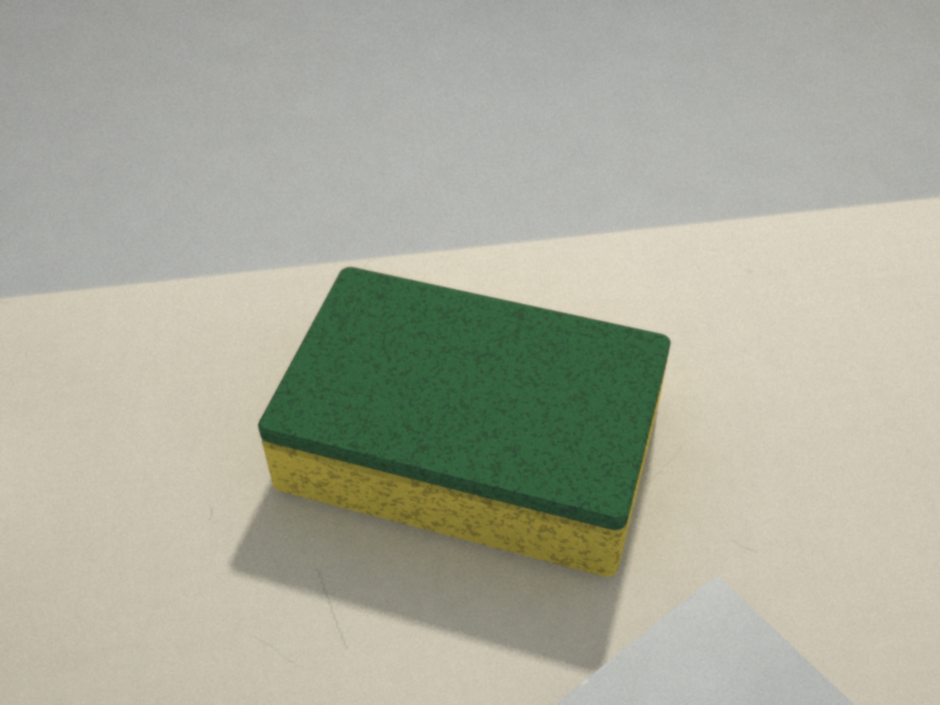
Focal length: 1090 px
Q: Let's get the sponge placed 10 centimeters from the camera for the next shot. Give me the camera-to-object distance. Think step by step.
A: Physical size ≈ 7.3 cm
Endpoints: (429, 530), (487, 296)
Size in pixels = sqrt((487 - 429)^2 + (530 - 296)^2) = 241 px
Depth = focal length * physical size / size in pixels = 1090 * 7.3 / 241 = 33.0 cm
